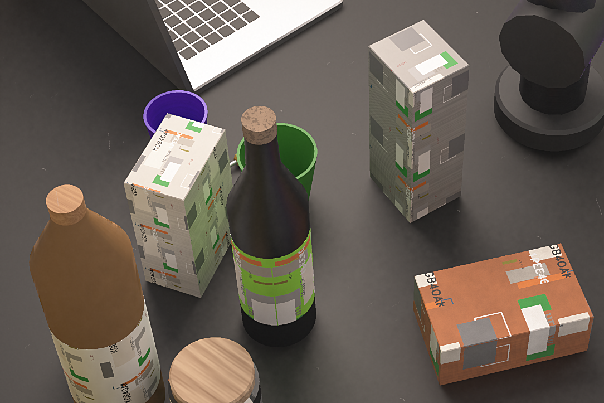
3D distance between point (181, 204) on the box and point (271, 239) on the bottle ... 0.11 m
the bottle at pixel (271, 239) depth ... 1.26 m
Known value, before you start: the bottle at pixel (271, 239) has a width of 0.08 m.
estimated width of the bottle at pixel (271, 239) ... 0.08 m
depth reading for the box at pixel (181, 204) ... 1.44 m
